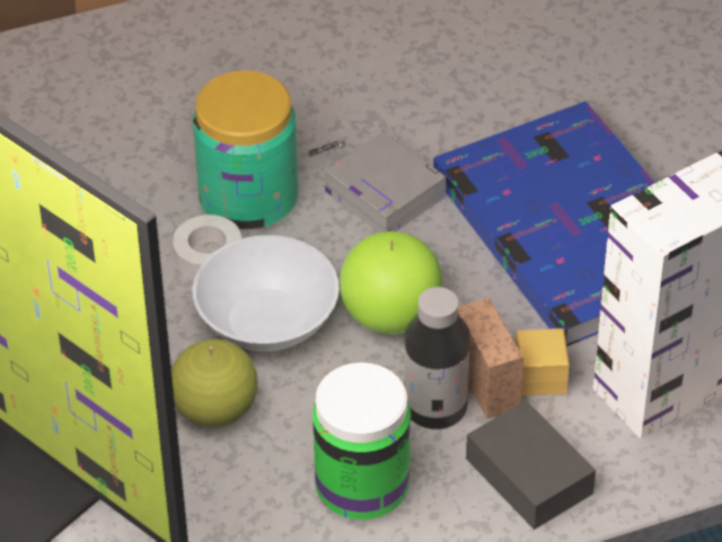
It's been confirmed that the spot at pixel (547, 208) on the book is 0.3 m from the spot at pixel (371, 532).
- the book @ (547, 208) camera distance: 1.7 m
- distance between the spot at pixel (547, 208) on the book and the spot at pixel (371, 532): 0.3 m
